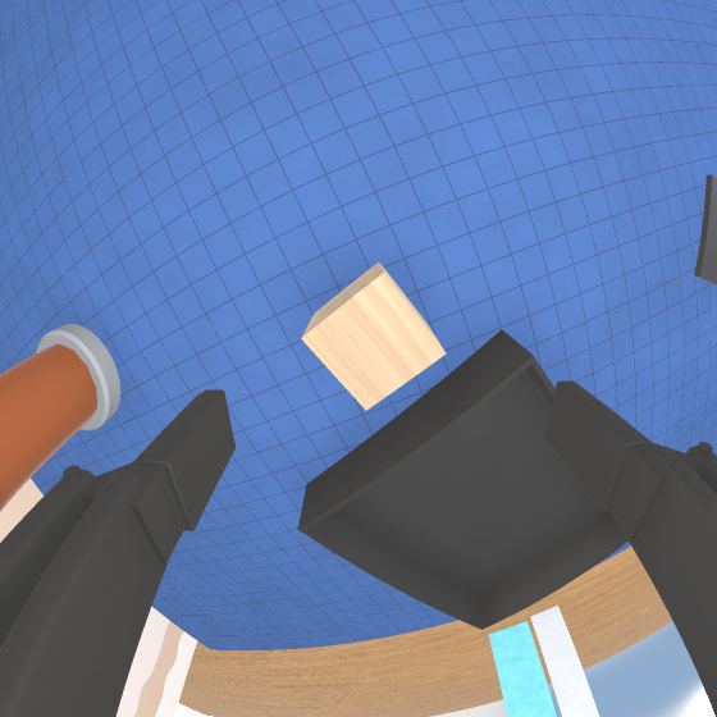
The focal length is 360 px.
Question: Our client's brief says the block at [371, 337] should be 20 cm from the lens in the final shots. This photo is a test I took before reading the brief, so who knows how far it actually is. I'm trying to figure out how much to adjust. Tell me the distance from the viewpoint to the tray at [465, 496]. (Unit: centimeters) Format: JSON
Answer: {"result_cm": 27.2}

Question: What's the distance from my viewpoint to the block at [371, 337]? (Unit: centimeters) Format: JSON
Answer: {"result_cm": 17.3}

